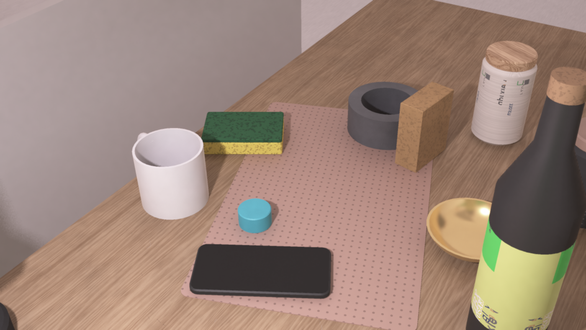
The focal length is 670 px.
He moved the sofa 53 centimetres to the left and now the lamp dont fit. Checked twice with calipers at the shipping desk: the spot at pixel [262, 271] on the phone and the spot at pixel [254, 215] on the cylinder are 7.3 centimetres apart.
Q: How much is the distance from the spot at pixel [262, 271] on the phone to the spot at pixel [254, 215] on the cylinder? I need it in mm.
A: 73 mm.
